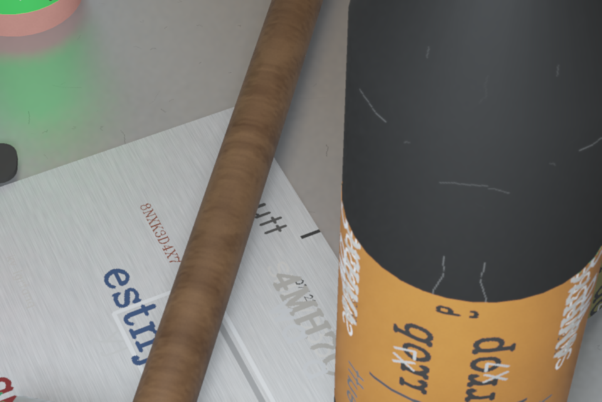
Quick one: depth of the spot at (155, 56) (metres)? 0.767
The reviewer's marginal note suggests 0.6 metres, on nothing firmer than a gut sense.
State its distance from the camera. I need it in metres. 0.767
